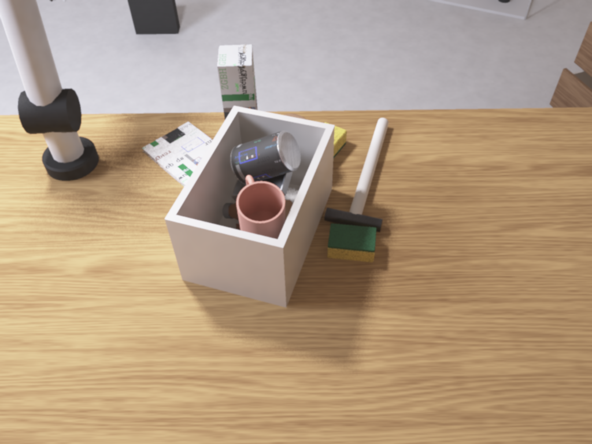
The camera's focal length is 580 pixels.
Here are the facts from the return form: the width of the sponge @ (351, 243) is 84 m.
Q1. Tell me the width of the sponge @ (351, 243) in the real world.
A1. Roughly 84mm. The 84 m figure must have the wrong number or unit.

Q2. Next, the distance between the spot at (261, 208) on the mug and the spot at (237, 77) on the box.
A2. about 311mm

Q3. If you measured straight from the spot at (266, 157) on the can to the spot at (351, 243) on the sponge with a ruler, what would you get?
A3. about 221mm

